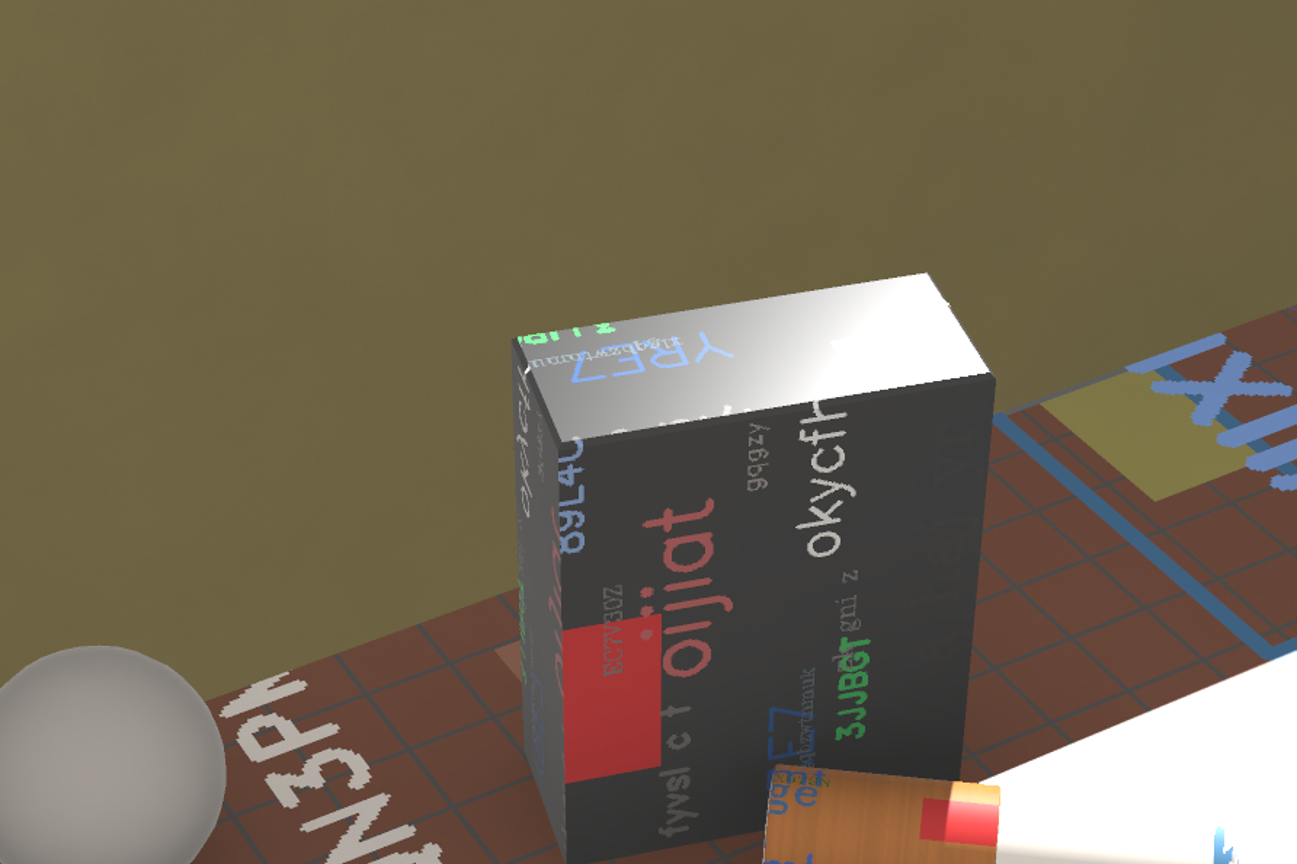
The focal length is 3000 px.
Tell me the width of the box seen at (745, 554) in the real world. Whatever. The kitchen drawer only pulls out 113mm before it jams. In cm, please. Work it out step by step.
Distance ≈ 46.0 cm
Opposite edges: (519, 606), (981, 533)
Size in the image = √((981 - 519)² + (606 - 533)²) = 468 px
Physical size = distance · size in the image / focal length = 46.0 · 468 / 3000 = 7.2 cm
